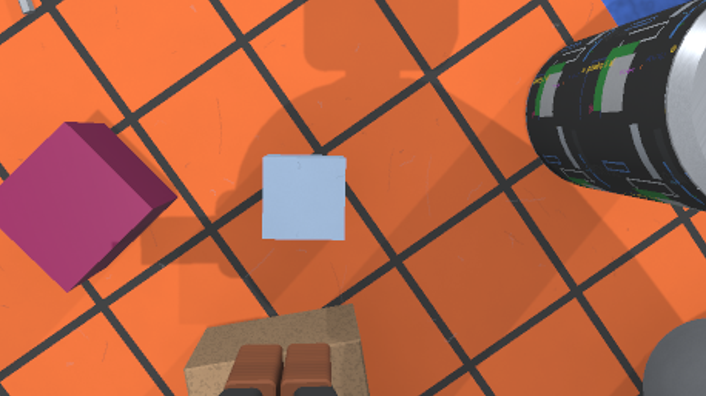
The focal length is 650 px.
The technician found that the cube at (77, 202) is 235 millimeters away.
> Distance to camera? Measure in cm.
23.5 cm
